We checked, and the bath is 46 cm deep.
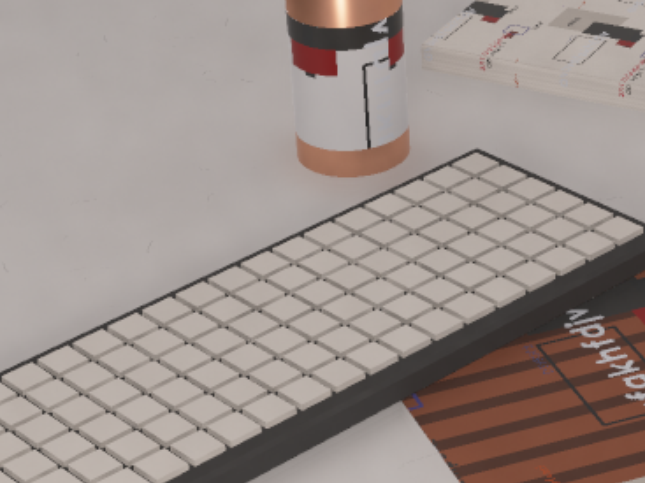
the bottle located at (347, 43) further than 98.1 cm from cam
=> yes
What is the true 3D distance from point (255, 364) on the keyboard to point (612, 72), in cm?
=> 32.6 cm
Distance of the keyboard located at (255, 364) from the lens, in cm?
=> 107.3 cm
